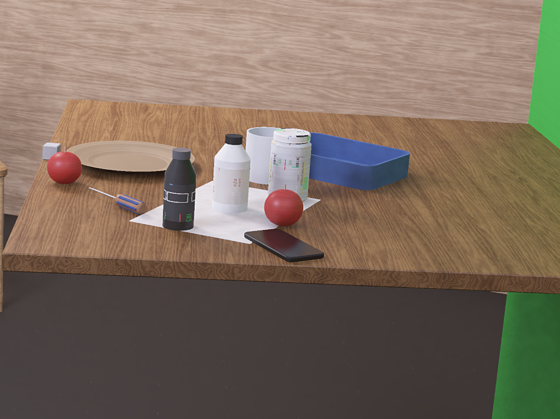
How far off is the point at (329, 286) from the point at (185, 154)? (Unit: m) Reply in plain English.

The straight-line distance between the point at (185, 154) and the point at (329, 286) is 2.46 metres.

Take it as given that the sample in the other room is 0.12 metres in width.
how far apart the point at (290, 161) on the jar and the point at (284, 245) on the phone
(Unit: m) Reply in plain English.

The Euclidean distance from the point at (290, 161) on the jar to the point at (284, 245) on the phone measures 0.28 metres.

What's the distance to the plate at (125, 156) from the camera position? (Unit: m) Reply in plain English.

The plate at (125, 156) has a depth from the camera of 2.57 metres.

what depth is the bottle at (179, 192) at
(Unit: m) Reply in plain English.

In camera coordinates, the bottle at (179, 192) has a depth of 2.11 metres.

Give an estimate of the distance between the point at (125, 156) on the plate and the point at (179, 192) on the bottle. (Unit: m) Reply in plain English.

The distance from the point at (125, 156) on the plate to the point at (179, 192) on the bottle is 0.49 metres.

